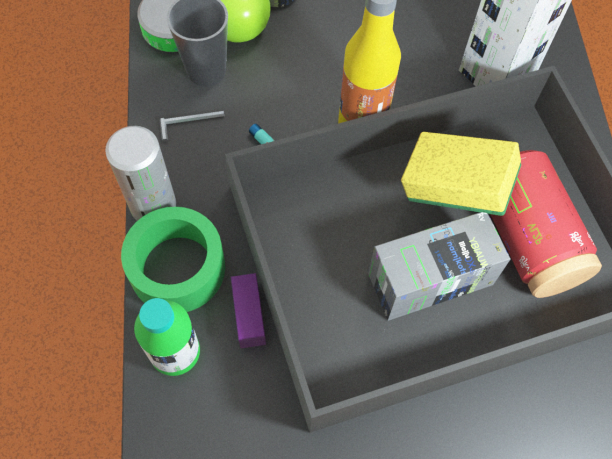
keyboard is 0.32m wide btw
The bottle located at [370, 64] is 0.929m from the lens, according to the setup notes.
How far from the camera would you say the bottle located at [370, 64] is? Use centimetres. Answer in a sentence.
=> Along the camera's viewing axis, the bottle located at [370, 64] is 92.9 centimetres out.
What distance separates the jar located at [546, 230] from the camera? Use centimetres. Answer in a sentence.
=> The distance from the camera to the jar located at [546, 230] is 92.5 centimetres.
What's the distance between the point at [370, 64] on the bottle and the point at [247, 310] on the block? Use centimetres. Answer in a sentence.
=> The direct distance between the point at [370, 64] on the bottle and the point at [247, 310] on the block works out to 34 centimetres.
